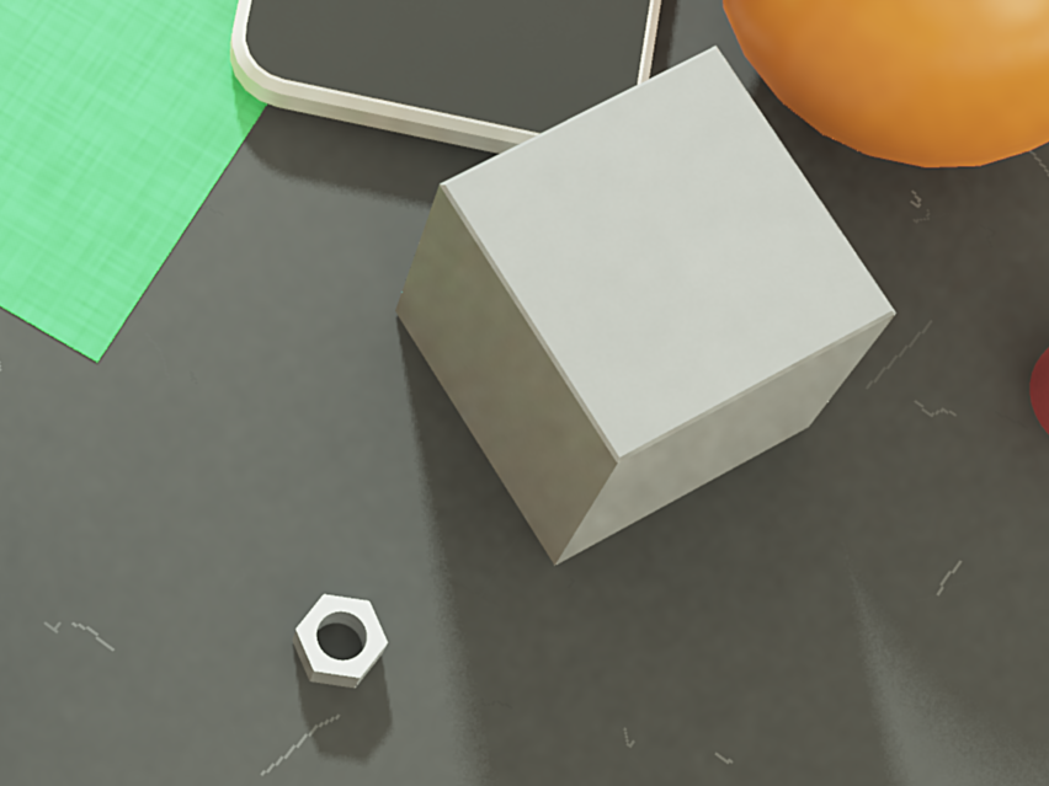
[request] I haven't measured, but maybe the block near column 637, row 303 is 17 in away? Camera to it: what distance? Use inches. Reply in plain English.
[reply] Depth: 17.5 in.
